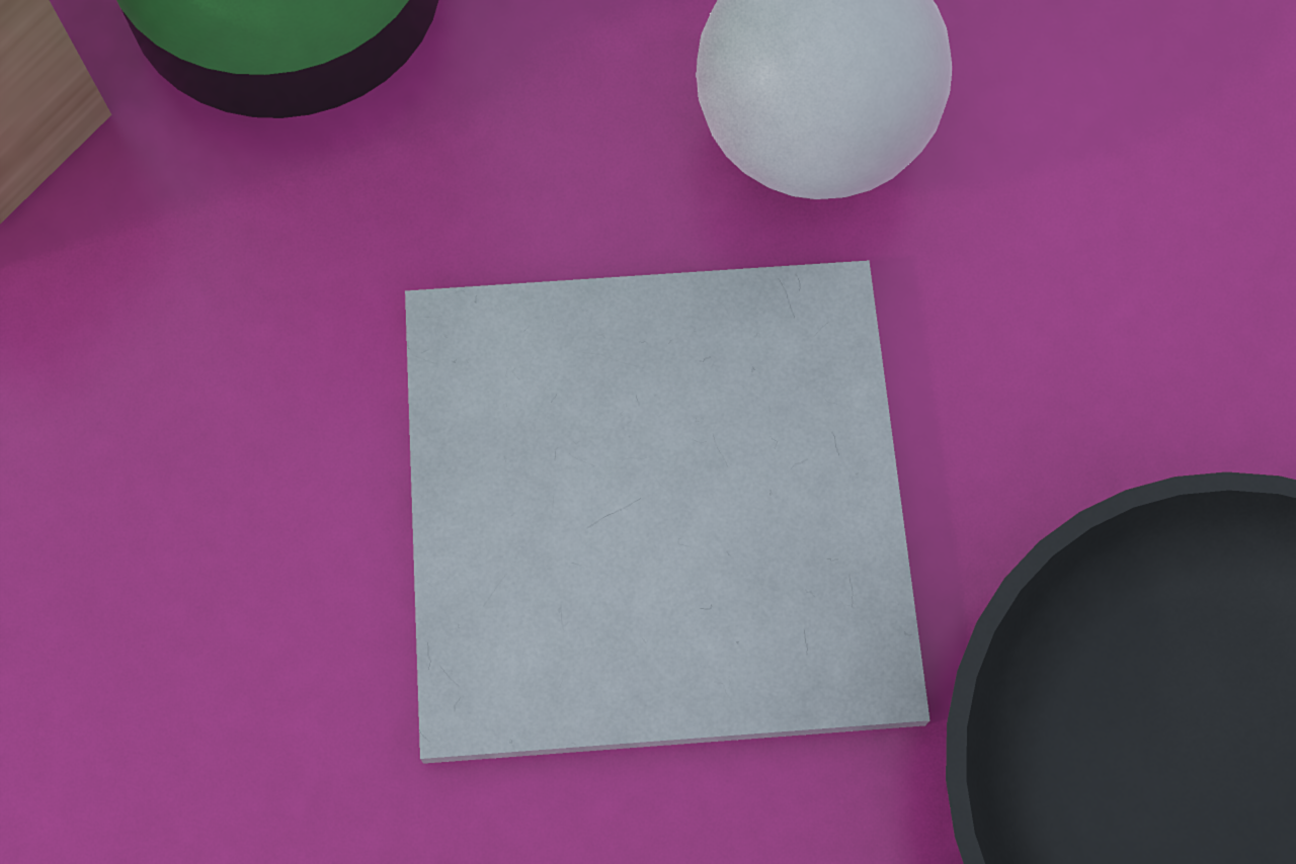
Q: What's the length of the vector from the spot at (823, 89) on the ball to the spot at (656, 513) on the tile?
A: approximately 73 mm
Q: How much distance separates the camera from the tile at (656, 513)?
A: approximately 285 mm
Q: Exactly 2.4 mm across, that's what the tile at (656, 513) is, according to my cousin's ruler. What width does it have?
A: That 2.4 mm doesn't fit this picture. I'd estimate 80 mm.
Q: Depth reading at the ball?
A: approximately 274 mm
